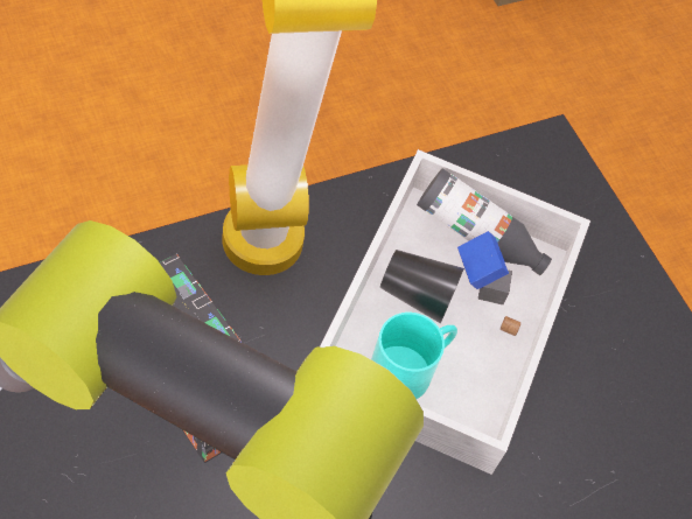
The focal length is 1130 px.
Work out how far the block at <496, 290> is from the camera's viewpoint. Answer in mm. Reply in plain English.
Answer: It's roughly 1532 mm from the lens.
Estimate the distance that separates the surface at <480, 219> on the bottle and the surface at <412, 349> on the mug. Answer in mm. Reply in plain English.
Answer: About 204 mm apart.
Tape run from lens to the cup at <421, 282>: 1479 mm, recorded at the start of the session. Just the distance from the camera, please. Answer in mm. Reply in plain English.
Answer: The answer is 1479 mm.
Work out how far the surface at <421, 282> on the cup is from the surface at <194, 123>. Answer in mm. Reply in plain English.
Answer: I get 1195 mm.
